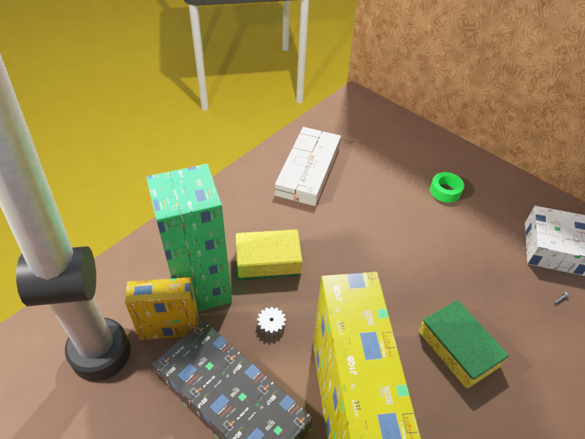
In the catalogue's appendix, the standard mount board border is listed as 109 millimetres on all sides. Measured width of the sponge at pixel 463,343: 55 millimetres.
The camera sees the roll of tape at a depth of 686 millimetres.
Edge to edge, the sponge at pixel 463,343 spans 55 millimetres.
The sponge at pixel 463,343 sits 534 millimetres from the camera.
